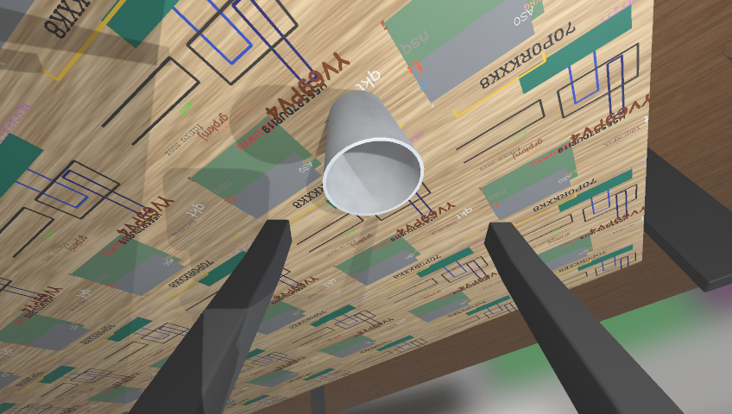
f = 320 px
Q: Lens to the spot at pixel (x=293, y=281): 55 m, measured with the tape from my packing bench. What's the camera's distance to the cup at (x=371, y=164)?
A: About 33 cm.
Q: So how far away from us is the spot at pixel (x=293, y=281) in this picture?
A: 55 m can't be right. It looks like about 55 cm.
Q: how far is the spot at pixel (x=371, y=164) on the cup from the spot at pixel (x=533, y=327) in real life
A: approx 25 cm
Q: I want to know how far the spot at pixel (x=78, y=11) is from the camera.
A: It's roughly 24 cm from the lens.
